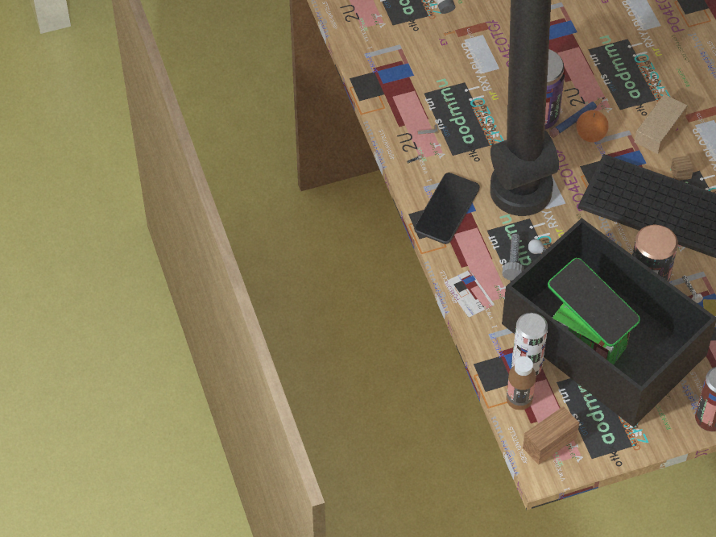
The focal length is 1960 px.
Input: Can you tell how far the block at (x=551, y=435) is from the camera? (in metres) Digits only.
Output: 3.27
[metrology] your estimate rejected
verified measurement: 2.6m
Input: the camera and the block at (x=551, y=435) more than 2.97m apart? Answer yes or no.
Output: No.
